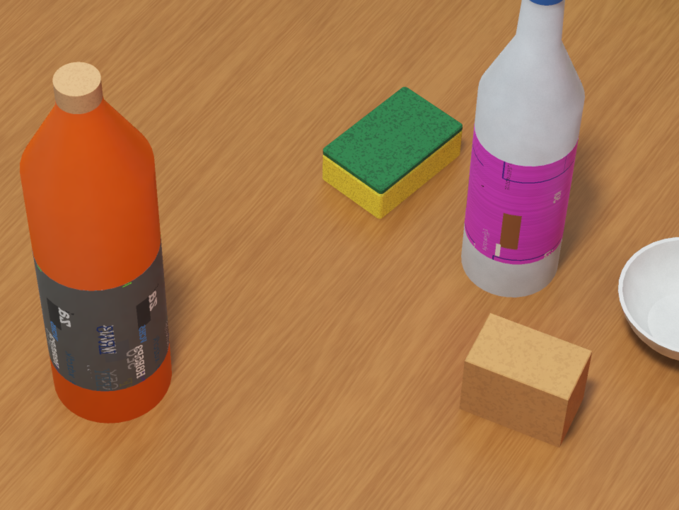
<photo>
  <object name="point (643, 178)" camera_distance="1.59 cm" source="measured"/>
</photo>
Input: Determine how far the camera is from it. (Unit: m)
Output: It looks closer to 1.59m, so I'd double-check that 1.59 cm.
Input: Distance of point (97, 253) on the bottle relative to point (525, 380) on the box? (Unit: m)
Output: 0.32m
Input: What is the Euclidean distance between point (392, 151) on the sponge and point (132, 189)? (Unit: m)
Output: 0.35m
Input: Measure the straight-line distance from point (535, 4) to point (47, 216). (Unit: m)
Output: 0.35m
